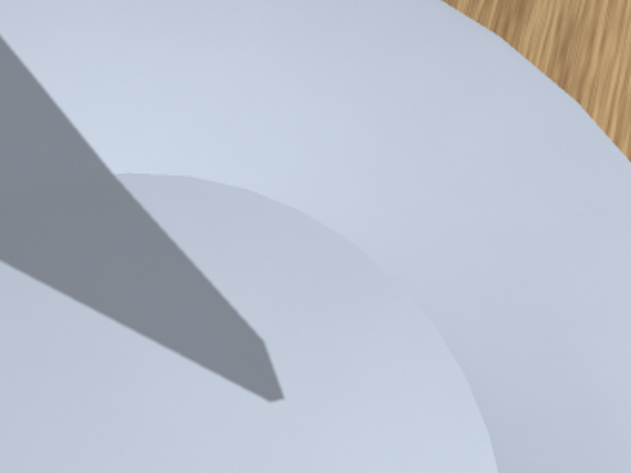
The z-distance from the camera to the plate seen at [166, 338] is 13.2 cm.
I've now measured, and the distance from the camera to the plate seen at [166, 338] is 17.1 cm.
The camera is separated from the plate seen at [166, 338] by 17.1 cm.
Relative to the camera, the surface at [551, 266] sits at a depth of 19.4 cm.
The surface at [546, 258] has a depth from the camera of 19.5 cm.
